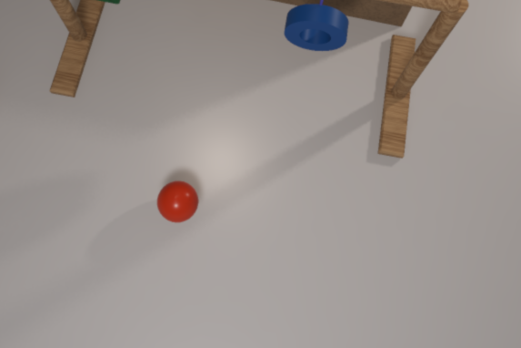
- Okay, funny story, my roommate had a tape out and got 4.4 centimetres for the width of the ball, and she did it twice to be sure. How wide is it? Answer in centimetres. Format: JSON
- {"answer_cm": 4.4}
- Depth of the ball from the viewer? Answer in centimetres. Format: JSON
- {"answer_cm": 63.5}
